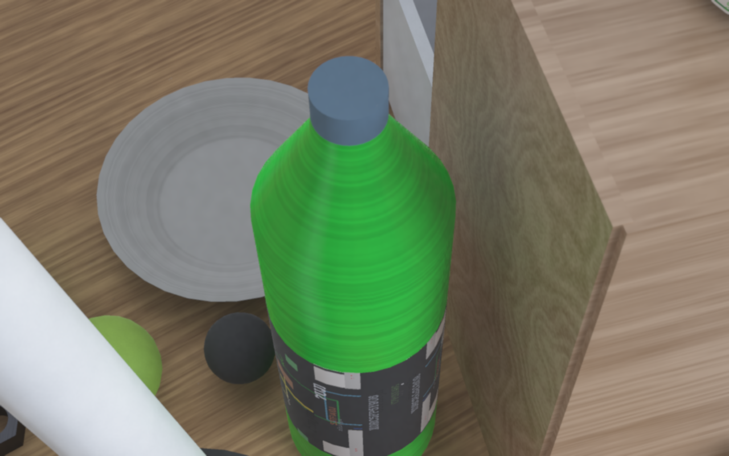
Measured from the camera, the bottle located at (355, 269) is 46 centimeters away.
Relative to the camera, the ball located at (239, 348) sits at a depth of 67 centimeters.
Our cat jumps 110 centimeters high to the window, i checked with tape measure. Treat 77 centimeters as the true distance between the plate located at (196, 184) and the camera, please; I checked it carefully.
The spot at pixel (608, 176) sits 38 centimeters from the camera.
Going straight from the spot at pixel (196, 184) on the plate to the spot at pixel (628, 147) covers 43 centimeters.
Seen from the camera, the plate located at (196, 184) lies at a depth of 77 centimeters.
